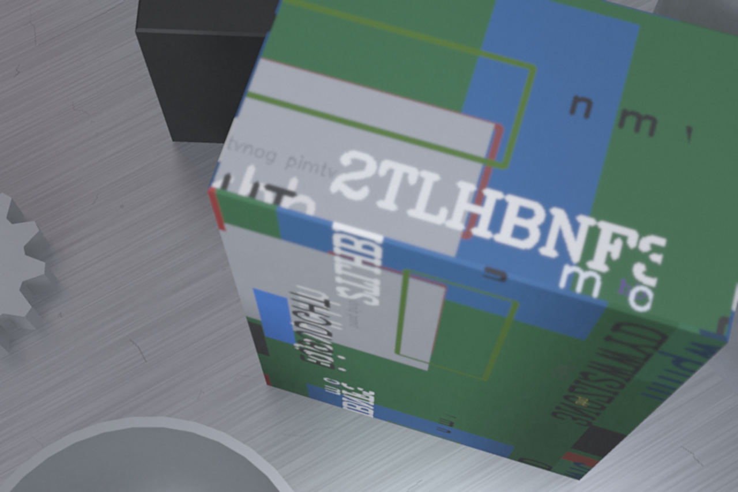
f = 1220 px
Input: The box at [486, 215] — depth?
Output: 23.2 cm.
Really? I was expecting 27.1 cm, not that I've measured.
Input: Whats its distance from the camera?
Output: 23.2 cm.
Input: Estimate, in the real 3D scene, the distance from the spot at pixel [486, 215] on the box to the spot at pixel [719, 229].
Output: 4.4 cm.
